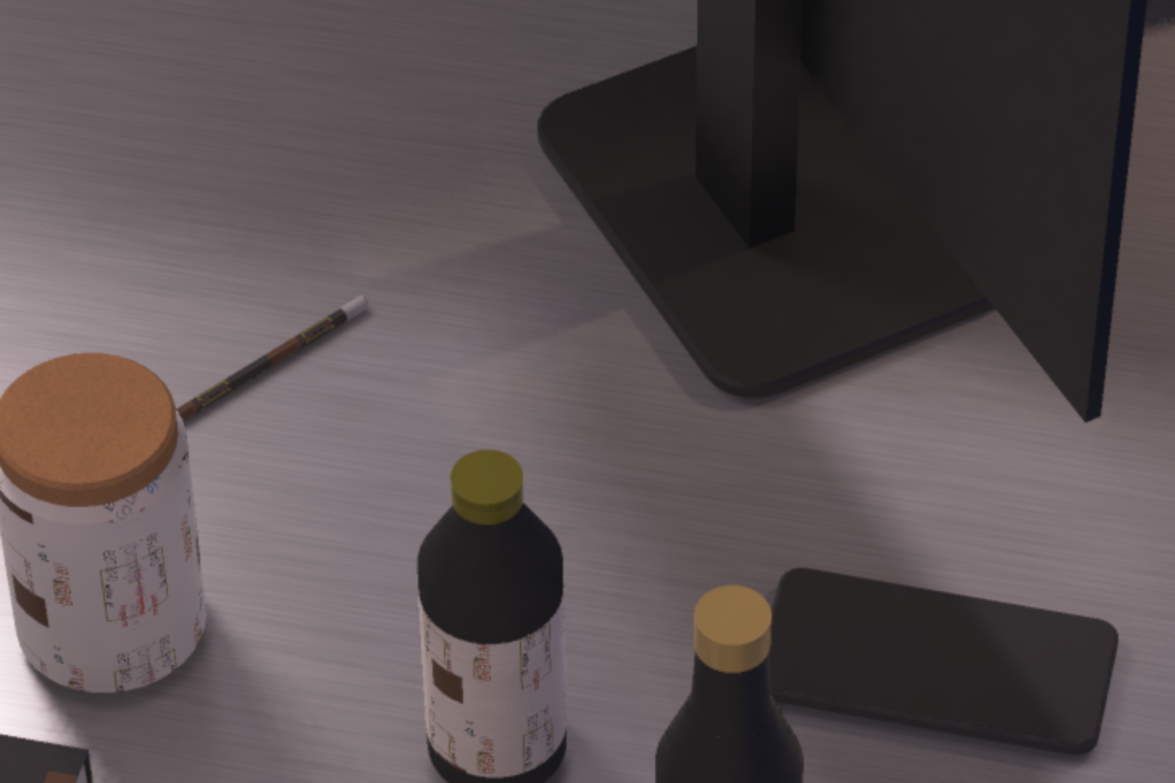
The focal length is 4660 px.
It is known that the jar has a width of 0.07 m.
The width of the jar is 0.07 m.
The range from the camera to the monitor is 1.7 m.
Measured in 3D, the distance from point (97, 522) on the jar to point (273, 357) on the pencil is 0.2 m.
